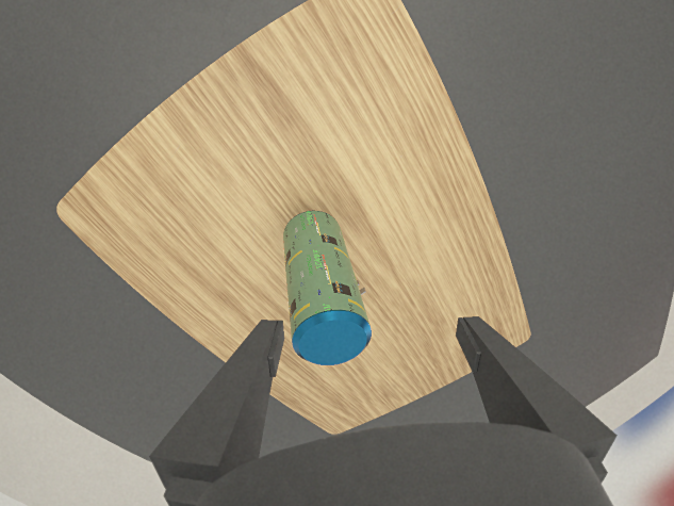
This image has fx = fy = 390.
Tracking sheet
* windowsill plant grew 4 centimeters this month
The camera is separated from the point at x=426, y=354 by 49 centimeters.
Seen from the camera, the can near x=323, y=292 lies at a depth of 24.9 centimeters.
